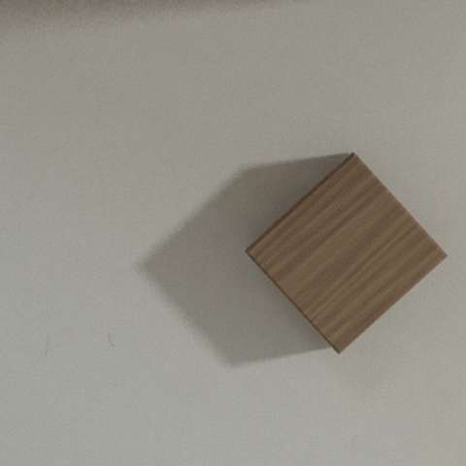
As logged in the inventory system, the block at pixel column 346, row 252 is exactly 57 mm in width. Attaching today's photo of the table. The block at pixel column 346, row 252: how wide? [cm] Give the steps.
Real span = 5.7 cm, as given
Answer: 5.7 cm
